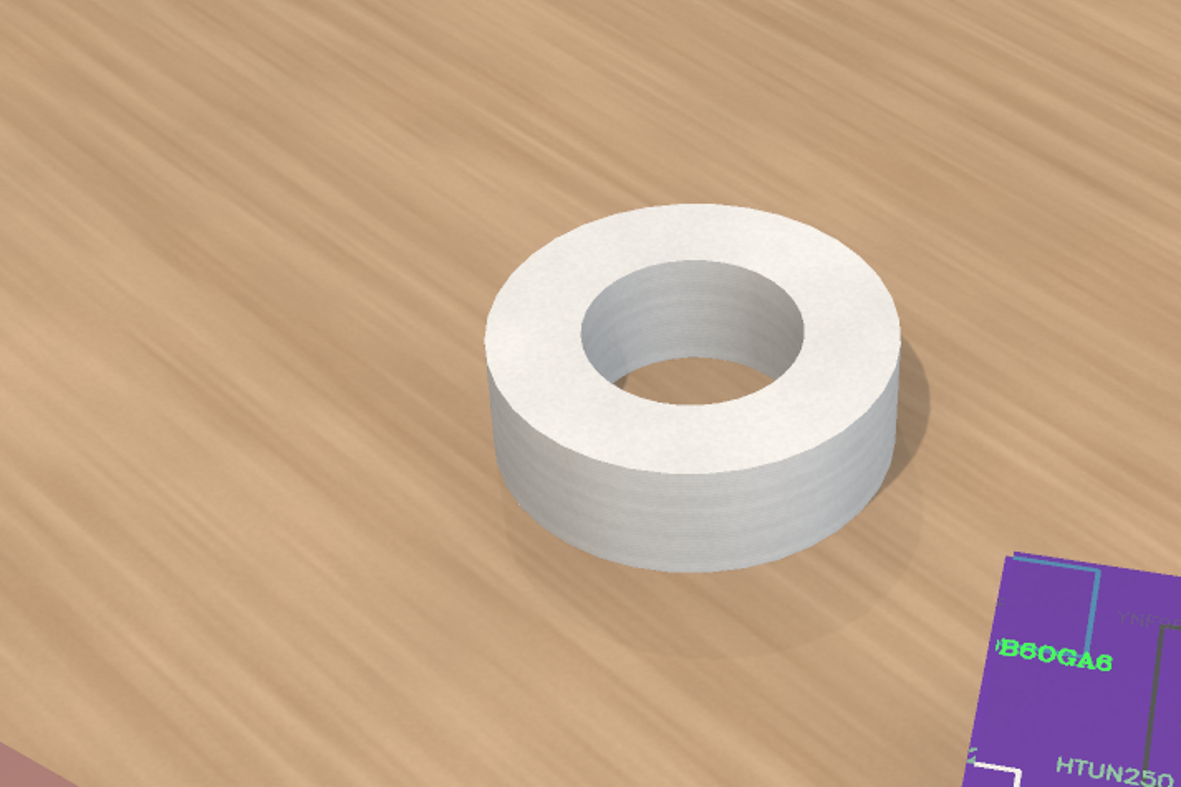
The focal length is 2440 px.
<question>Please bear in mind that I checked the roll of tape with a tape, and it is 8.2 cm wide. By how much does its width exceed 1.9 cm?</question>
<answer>6.3 cm</answer>
